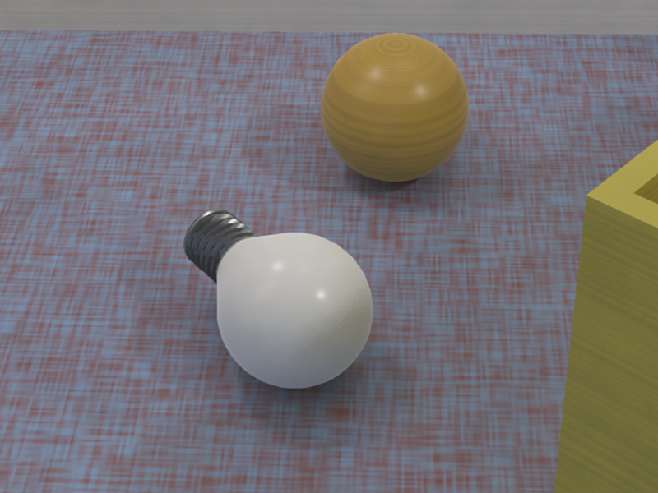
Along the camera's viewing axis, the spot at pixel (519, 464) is 549 mm out.
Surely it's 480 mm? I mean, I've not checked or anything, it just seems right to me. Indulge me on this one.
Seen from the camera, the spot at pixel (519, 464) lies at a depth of 549 mm.
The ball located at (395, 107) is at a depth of 645 mm.
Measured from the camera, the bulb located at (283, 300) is 545 mm away.
